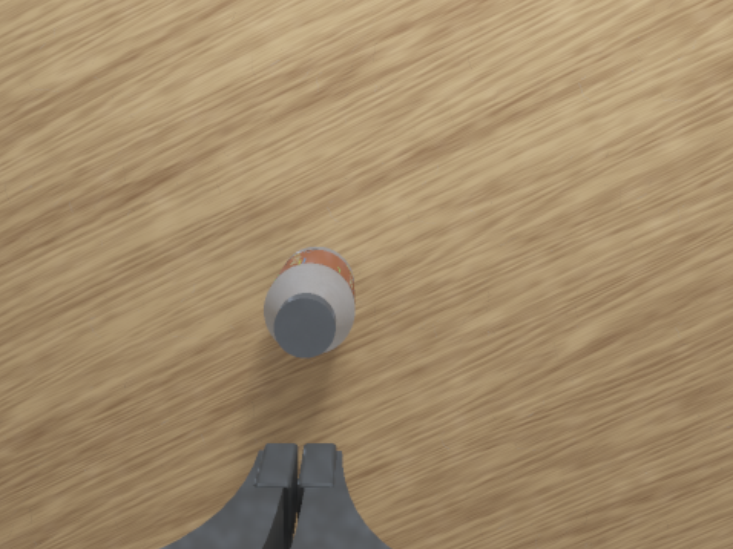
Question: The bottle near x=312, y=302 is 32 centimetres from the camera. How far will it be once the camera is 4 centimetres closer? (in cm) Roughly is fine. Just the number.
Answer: 28

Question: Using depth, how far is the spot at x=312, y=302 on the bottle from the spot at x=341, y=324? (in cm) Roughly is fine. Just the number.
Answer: 3

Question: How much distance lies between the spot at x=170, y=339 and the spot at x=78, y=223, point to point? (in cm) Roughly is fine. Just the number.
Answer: 9

